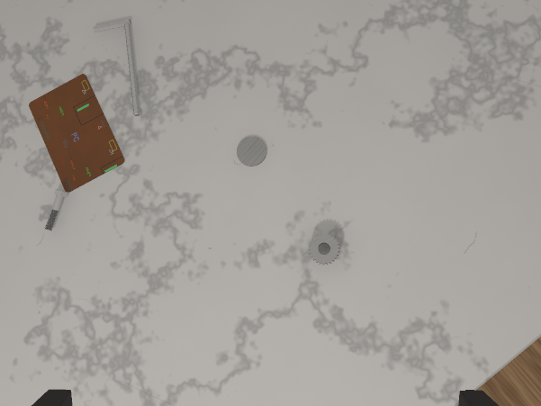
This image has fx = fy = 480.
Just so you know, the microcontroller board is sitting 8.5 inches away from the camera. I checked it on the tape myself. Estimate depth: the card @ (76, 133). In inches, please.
15.2
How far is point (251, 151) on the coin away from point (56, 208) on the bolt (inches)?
6.2
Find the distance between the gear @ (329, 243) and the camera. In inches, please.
13.5
